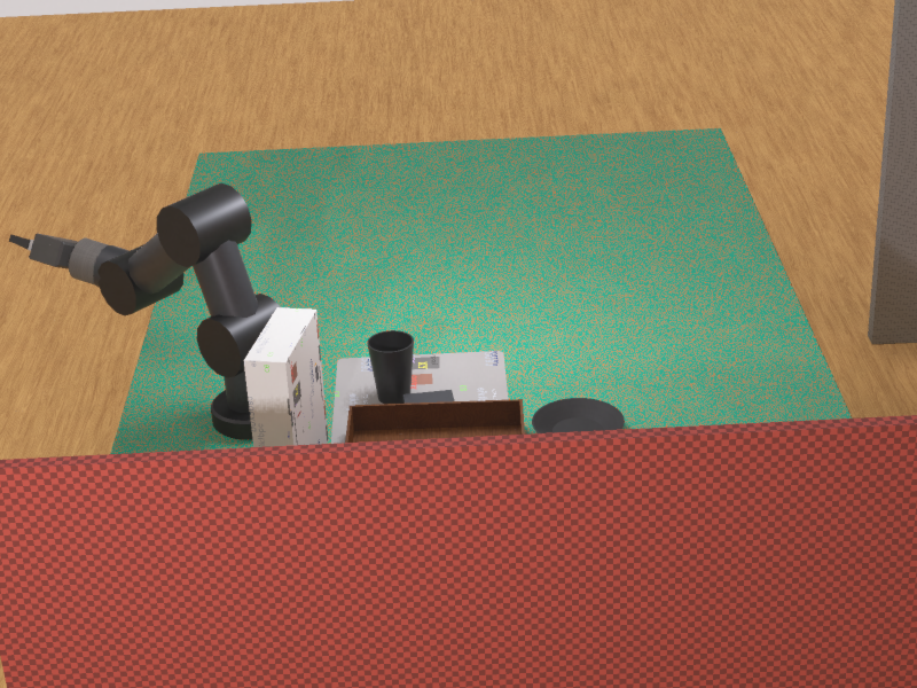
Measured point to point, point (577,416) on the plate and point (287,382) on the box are 0.51m apart.
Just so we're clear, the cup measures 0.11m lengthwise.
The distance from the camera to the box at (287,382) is 2.26m.
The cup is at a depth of 2.53m.
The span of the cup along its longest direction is 0.11m.
